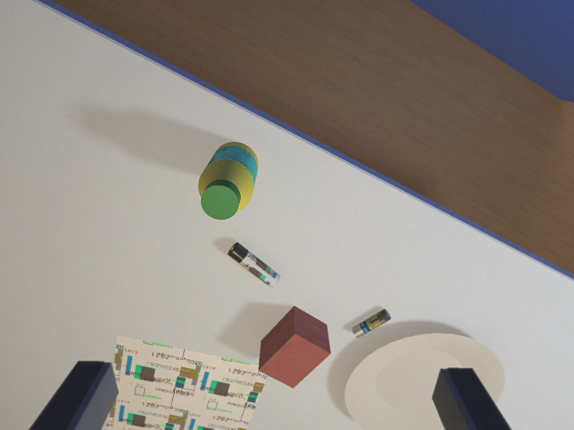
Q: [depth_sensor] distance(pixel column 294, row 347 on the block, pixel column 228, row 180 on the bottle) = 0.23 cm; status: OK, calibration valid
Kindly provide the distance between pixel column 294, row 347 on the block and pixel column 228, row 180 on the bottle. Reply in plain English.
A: That 0.23 cm doesn't fit this picture. I'd estimate 0.23m.
